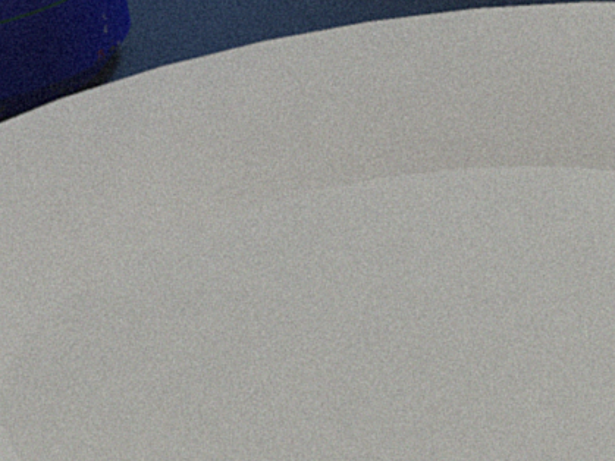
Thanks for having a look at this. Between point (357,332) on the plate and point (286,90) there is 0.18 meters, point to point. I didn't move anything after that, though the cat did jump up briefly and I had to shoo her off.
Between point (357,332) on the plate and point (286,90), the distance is 0.18 meters.
